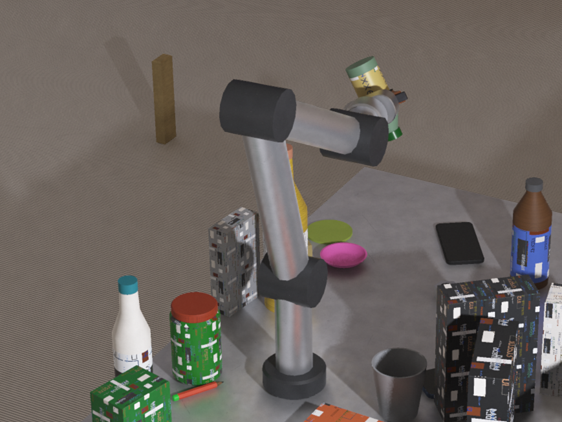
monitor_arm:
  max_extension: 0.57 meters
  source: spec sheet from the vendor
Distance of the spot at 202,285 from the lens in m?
It's about 4.83 meters away.

